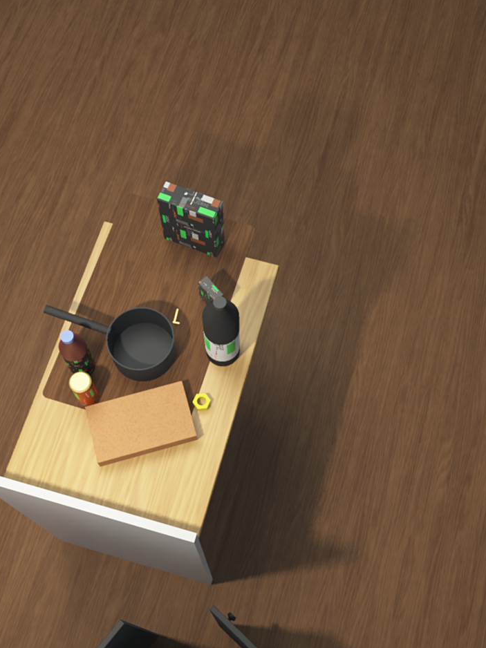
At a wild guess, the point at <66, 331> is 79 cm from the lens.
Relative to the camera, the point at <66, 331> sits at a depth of 196 cm.
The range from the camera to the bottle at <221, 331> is 193 cm.
